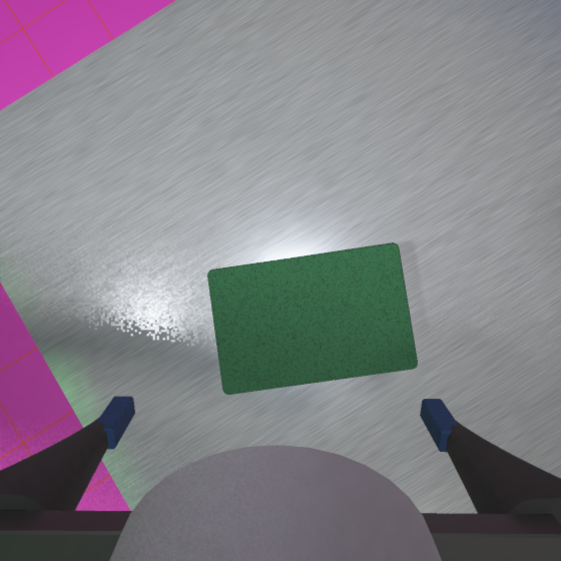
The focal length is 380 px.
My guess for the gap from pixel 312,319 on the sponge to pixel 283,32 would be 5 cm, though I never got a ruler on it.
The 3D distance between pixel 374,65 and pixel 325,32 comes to 3 cm.
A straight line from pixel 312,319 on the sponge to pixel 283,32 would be 16 cm long.
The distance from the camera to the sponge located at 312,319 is 18 cm.
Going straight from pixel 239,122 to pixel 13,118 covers 13 cm.
